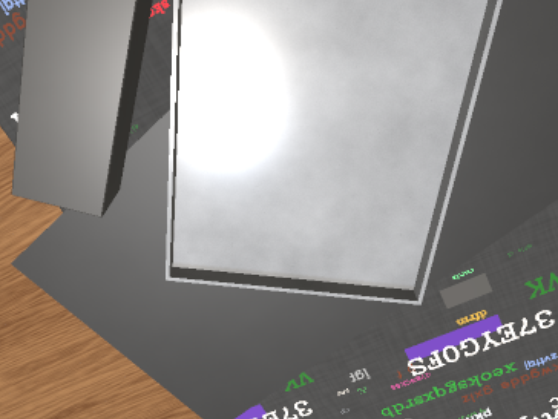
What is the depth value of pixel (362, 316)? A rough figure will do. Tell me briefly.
19 inches or so.

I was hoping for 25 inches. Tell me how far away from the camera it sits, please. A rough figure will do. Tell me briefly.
Roughly 19 inches.

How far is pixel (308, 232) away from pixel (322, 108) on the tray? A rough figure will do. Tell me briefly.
roughly 4 inches

